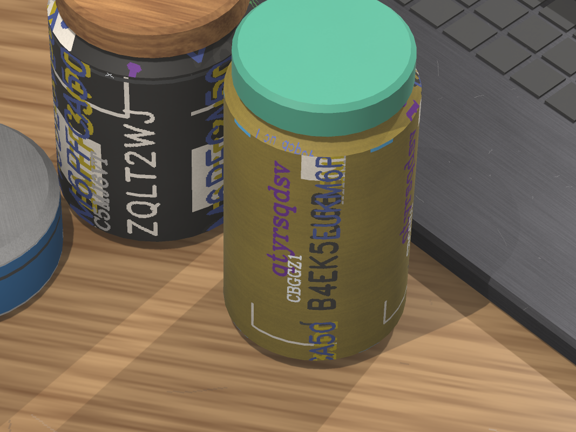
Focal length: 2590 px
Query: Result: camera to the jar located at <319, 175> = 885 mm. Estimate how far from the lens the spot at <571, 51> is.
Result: The camera is 1064 mm from the spot at <571, 51>.
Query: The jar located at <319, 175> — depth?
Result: It's 885 mm away.
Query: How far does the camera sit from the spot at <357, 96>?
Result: The camera is 871 mm from the spot at <357, 96>.
